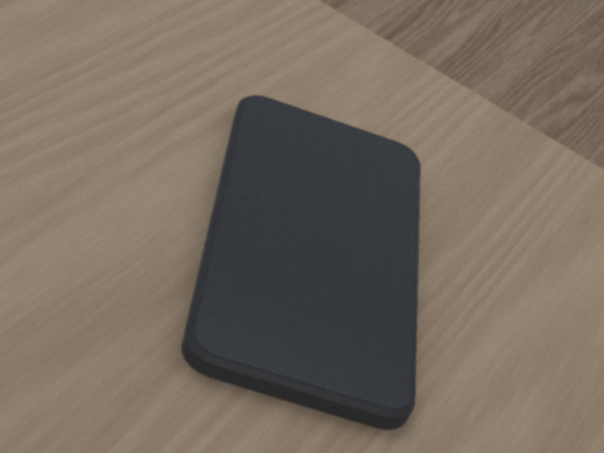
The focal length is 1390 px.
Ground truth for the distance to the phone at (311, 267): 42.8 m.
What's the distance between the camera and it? It looks closer to 42.8 centimetres, so I'd double-check that 42.8 m.
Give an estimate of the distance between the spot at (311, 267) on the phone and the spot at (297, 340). Approximately 3.5 centimetres.
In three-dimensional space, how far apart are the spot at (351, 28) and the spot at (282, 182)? Approximately 13.7 centimetres.
